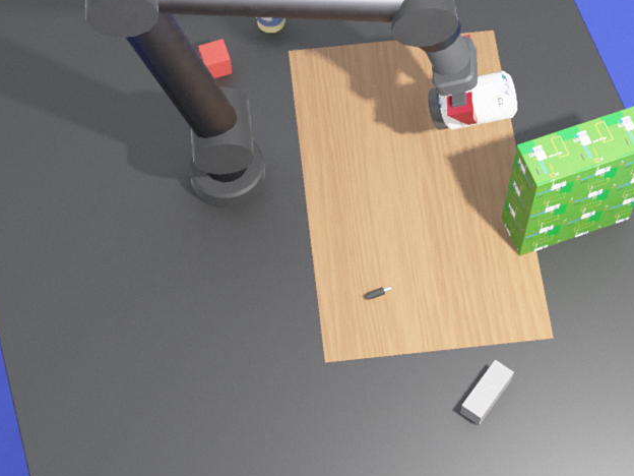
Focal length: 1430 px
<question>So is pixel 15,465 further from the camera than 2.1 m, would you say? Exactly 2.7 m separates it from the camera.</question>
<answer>Yes.</answer>
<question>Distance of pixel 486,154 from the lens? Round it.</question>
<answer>2.1 m.</answer>
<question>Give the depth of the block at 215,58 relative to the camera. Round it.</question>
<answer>2.1 m.</answer>
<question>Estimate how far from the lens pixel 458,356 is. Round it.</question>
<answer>2 m.</answer>
